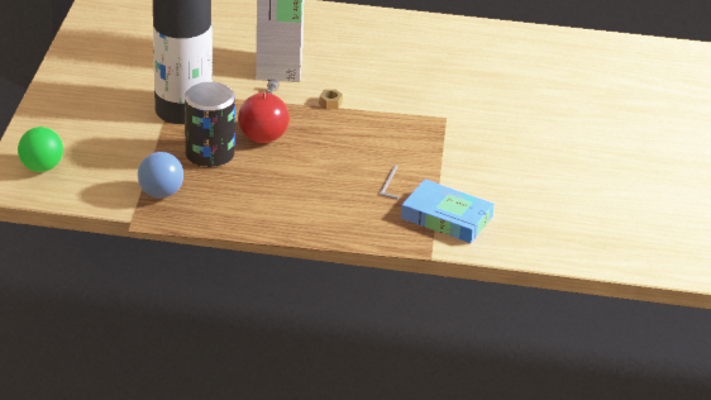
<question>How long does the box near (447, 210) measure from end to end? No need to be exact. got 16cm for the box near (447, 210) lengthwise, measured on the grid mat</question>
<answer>16cm</answer>
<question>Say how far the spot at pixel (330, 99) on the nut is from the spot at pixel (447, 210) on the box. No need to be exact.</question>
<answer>~45cm</answer>
